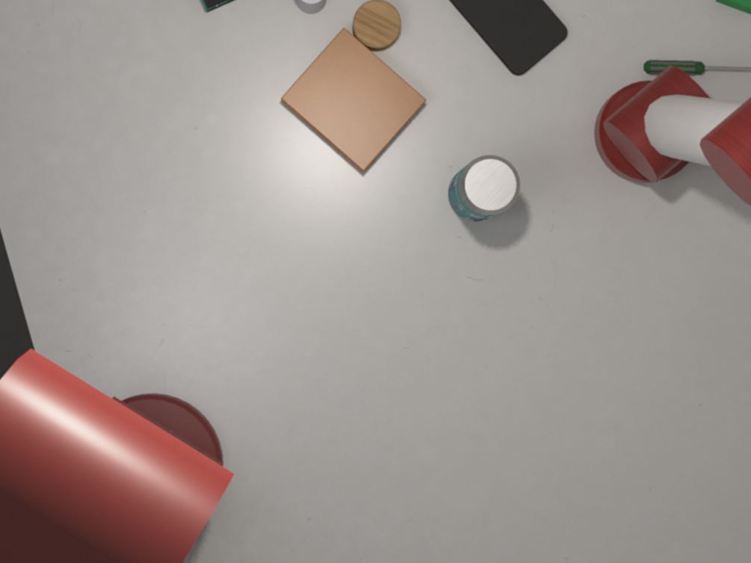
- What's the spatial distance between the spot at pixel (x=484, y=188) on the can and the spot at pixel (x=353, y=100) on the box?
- 18cm
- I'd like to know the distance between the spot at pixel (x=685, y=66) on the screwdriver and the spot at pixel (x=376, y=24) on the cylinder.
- 30cm
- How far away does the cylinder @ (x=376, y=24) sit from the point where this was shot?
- 161cm
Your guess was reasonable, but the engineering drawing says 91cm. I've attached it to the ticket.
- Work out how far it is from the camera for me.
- 91cm
